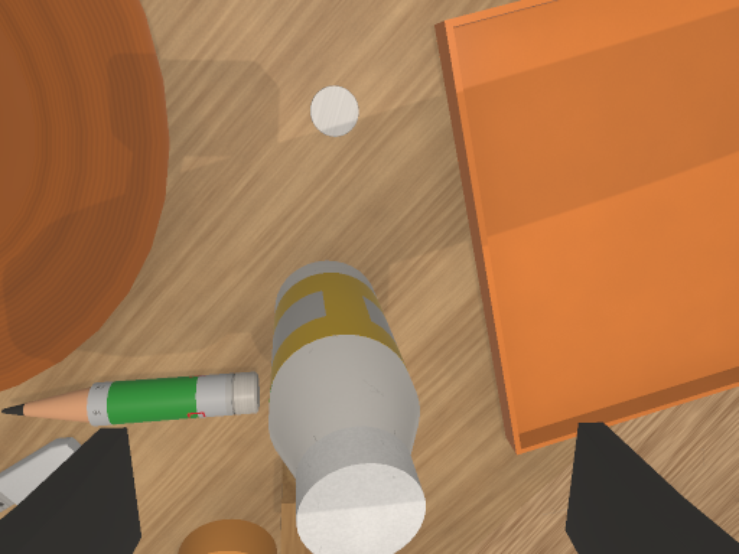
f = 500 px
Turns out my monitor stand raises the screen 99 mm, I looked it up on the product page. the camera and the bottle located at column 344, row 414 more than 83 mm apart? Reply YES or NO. YES
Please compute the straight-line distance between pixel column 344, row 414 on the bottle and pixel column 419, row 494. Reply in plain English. They're about 26 mm apart.
